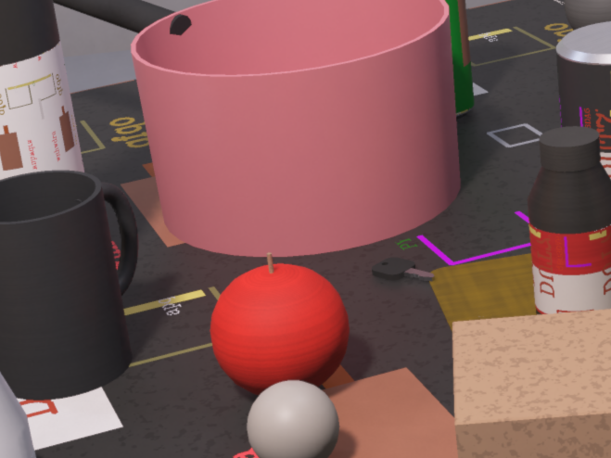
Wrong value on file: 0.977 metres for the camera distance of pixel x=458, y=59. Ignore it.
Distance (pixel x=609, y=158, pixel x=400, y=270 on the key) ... 0.136 metres
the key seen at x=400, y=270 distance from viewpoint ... 1.01 metres
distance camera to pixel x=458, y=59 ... 1.236 metres
